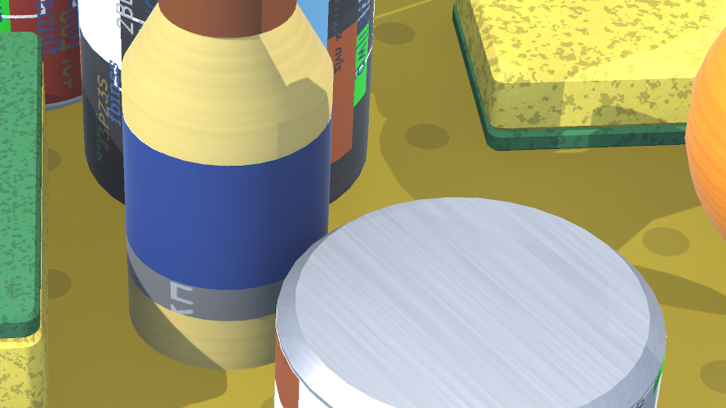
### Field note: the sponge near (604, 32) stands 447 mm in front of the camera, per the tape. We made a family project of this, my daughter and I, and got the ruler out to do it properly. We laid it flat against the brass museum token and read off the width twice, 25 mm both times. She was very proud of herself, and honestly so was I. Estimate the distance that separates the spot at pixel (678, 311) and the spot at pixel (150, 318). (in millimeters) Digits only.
100

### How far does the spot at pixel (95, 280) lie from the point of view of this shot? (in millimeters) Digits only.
405

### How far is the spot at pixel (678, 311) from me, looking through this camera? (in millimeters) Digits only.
404

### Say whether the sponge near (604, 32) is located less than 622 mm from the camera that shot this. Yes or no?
yes

